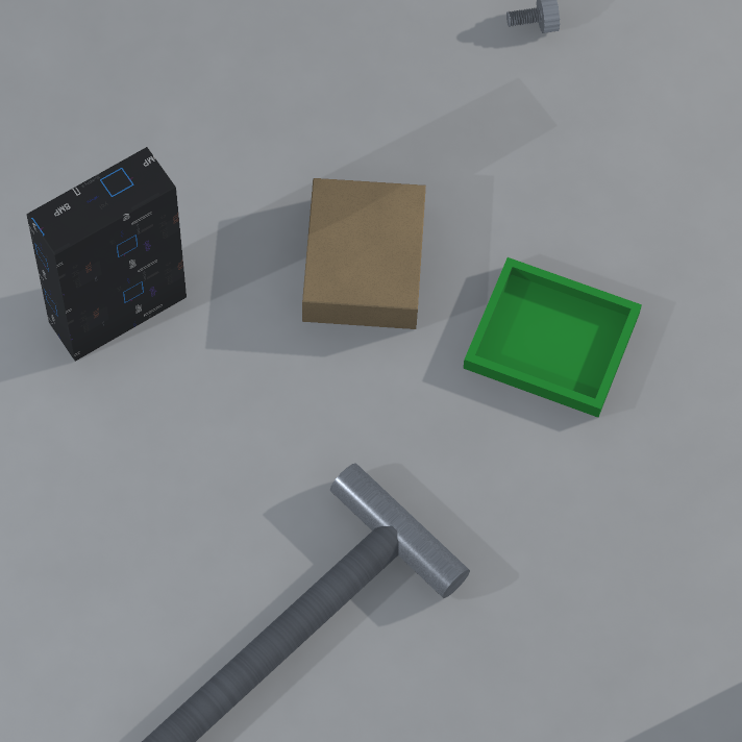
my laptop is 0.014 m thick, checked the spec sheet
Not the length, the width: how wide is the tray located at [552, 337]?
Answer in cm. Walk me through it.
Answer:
Depth ≈ 185.2 cm
Opposite edges: (485, 311), (620, 361)
Size in pixels = √((620 − 485)² + (361 − 311)²) = 144 px
Focal length ≈ 2590 px
Physical size = depth × size in pixels ÷ focal length = 185.2 × 144 ÷ 2590 = 10.3 cm
